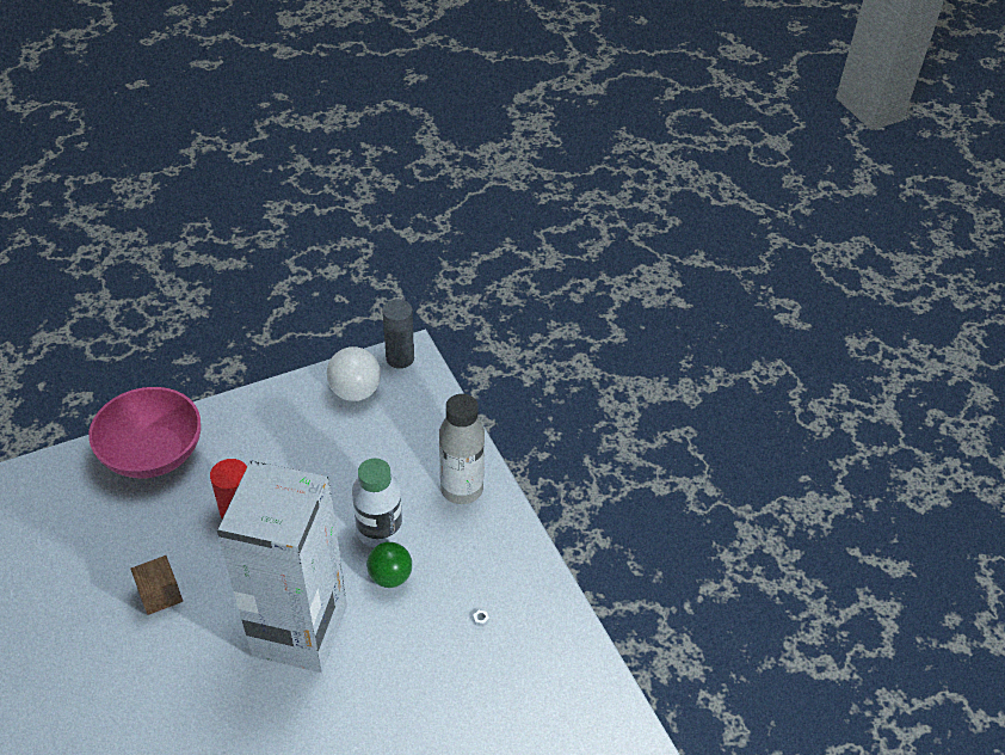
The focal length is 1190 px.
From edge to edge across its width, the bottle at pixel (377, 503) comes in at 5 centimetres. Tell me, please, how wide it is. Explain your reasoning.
True size = 5.0 cm (given)
Answer: 5.0 cm
